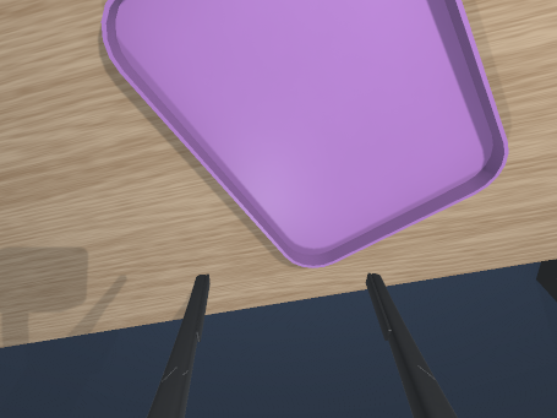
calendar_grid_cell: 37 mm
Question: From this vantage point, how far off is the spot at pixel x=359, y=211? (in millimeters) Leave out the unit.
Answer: 326

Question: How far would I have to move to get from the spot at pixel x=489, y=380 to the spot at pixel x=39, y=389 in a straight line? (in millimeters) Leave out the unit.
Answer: 2942

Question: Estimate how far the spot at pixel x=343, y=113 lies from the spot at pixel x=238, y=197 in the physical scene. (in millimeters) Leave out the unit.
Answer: 113

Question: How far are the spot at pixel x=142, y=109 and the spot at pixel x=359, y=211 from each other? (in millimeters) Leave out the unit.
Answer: 212

